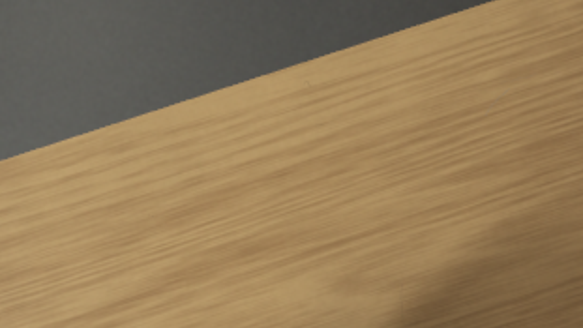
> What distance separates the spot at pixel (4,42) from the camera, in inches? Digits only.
44
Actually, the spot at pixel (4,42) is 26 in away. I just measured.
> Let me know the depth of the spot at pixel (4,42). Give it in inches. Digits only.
26
